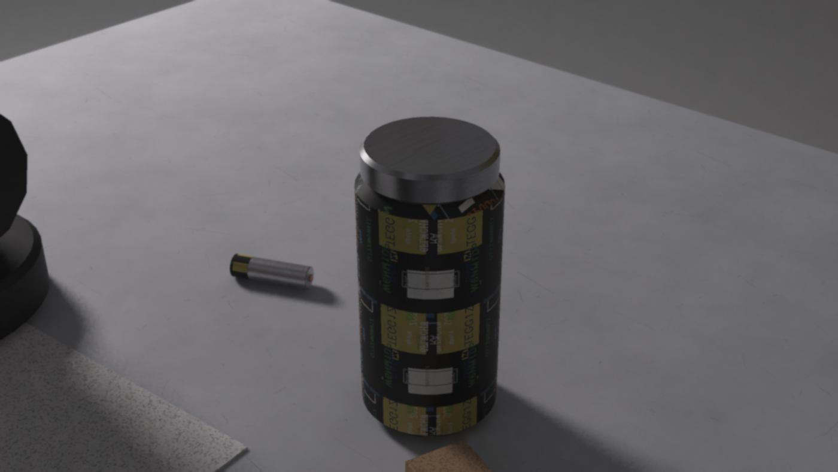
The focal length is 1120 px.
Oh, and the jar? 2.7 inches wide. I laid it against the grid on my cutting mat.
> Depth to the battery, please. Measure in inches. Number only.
26.9
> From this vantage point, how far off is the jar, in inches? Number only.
20.1
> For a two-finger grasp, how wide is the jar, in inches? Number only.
2.7
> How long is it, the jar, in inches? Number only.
6.3
